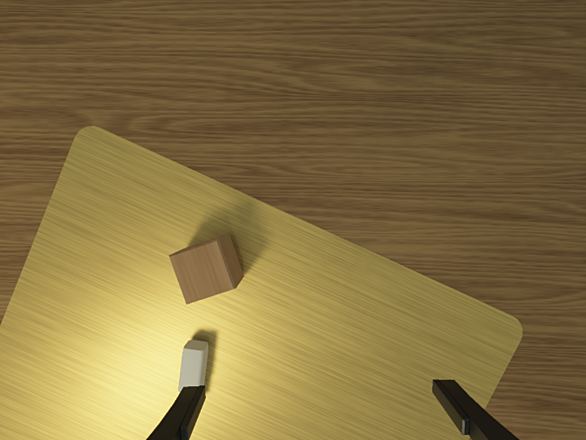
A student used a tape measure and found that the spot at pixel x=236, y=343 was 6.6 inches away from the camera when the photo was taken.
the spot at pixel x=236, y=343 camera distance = 6.6 inches.
